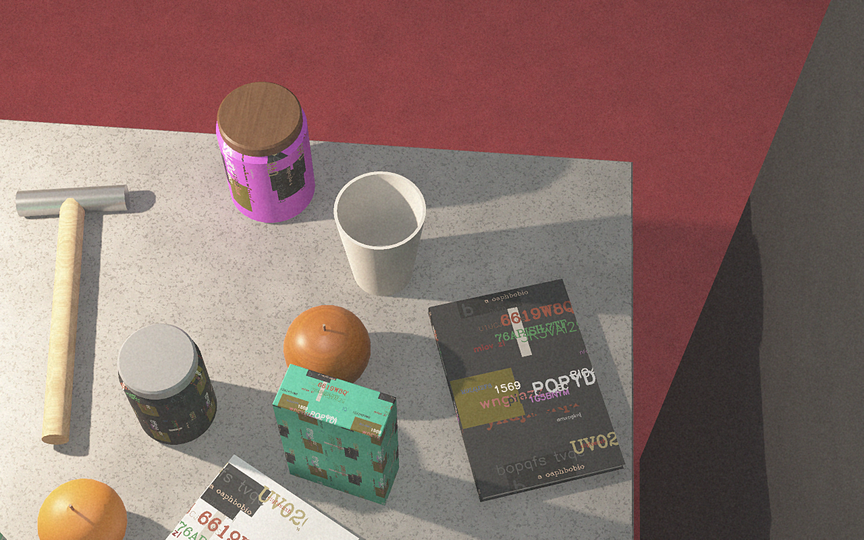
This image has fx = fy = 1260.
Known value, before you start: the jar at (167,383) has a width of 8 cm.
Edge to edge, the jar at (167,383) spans 8 cm.
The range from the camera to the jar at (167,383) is 121 cm.
